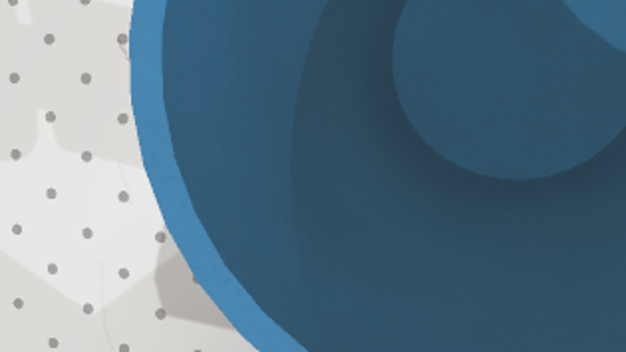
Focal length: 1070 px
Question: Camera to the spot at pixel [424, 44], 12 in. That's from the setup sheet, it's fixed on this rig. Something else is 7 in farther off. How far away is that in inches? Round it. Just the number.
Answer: 19

